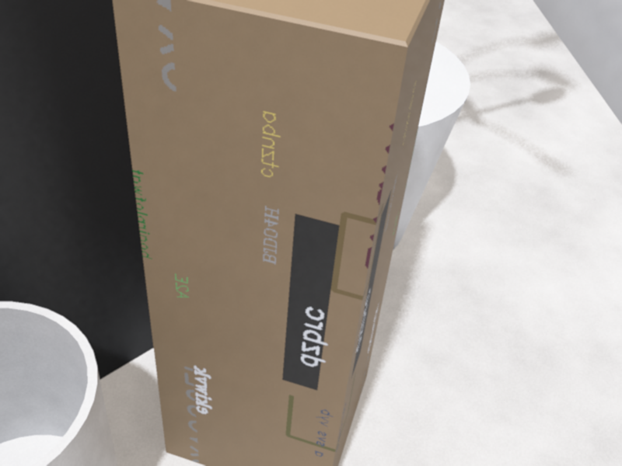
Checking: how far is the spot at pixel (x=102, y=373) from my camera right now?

330 mm

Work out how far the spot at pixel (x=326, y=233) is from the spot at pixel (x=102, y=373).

180 mm

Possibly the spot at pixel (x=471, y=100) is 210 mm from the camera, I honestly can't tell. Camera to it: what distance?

548 mm

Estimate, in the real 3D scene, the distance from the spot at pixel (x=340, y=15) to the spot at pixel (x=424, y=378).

226 mm

